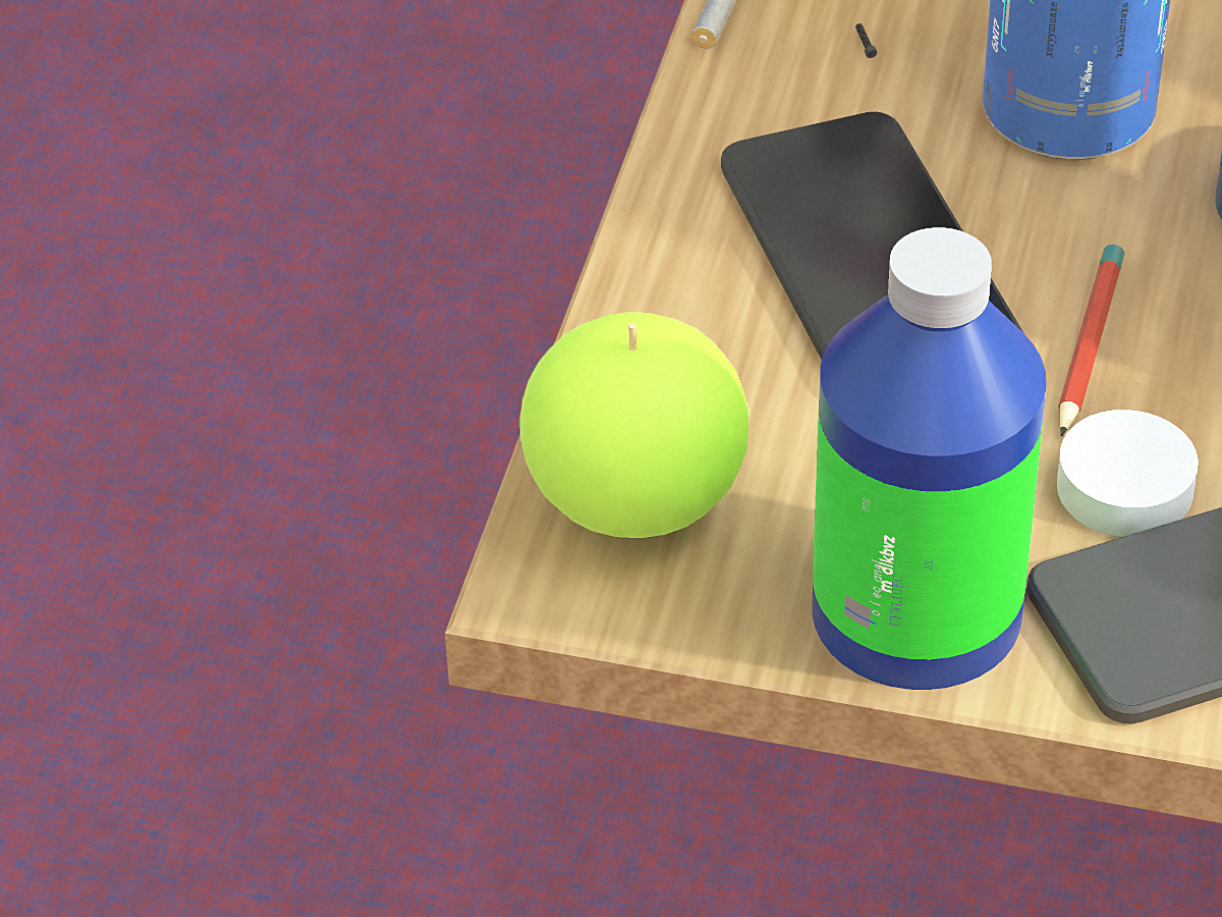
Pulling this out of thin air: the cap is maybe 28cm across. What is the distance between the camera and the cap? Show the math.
Physical span: about 4.6 cm
Edges: (1058, 466), (1195, 481)
Span in pixels = sqrt((1195 - 1058)^2 + (481 - 466)^2) = 138 px
Focal length: about 3270 px
Distance = focal length * physical span / span in pixels = 3270 * 4.6 / 138 = 109.0 cm
